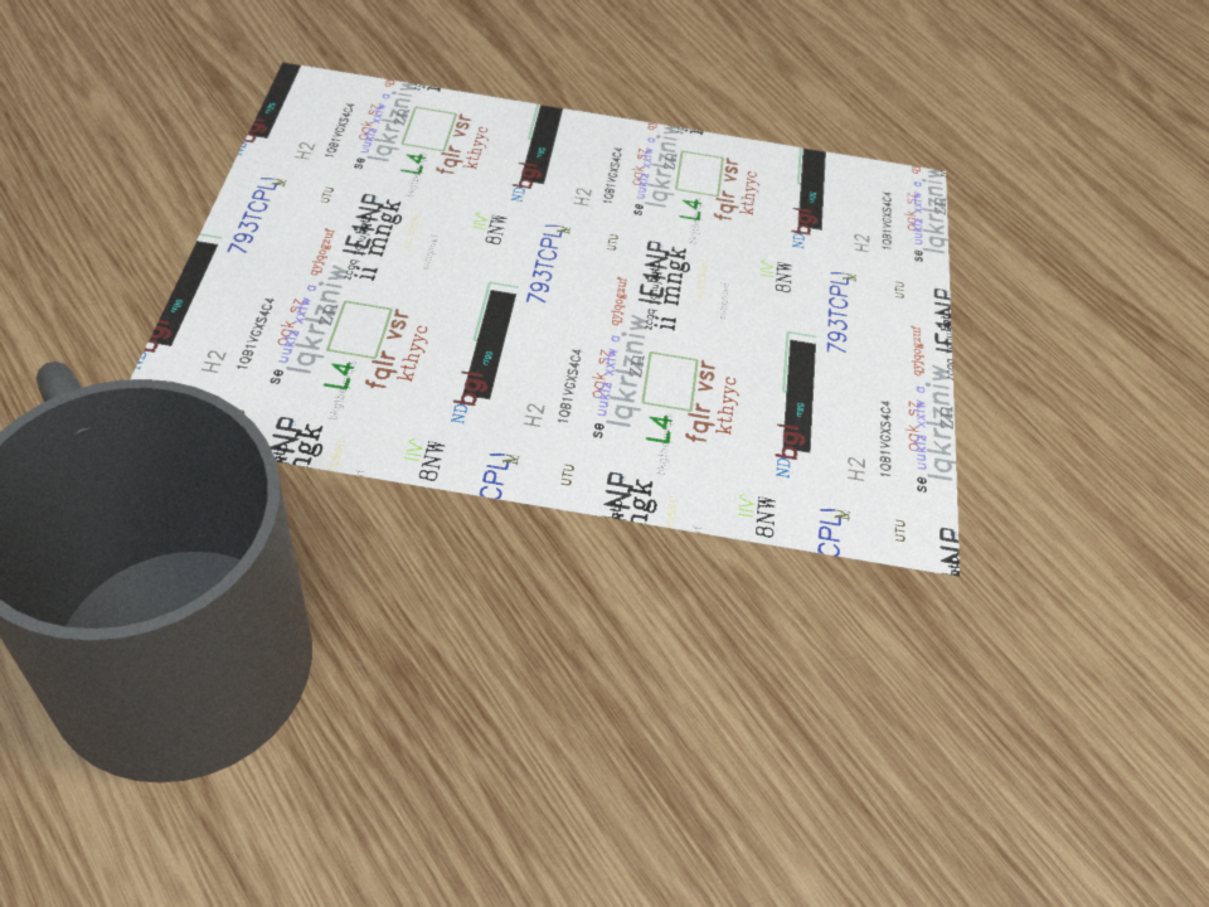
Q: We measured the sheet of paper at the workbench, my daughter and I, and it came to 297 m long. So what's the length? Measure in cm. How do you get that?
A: 297 m can't be right, so I'll go by the picture.
Distance from the camera ≈ 48.7 cm
Endpoints: (194, 247), (953, 374)
Apparent size = sqrt((953 - 194)^2 + (374 - 247)^2) = 770 px
Focal length ≈ 1260 px
Physical size = distance from the camera * apparent size / focal length = 48.7 * 770 / 1260 = 29.8 cm
